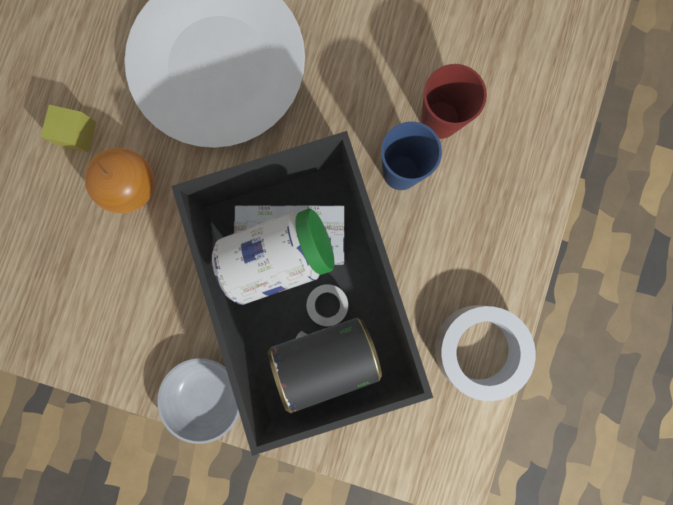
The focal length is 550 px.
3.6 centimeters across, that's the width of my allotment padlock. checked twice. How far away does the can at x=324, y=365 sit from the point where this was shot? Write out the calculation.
Actual size ≈ 7.2 cm
Edge pixels: (313, 332), (335, 396)
Size in the image = √((335 − 313)² + (396 − 332)²) = 68 px
Depth = focal length × actual size ÷ size in the image = 550 × 7.2 ÷ 68 = 58.2 cm
